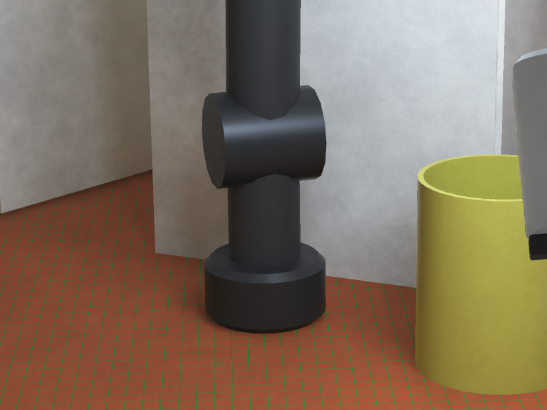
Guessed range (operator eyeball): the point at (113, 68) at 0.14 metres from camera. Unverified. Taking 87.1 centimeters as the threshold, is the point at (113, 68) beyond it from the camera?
yes
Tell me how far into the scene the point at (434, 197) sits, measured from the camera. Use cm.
approx. 88.1 centimeters
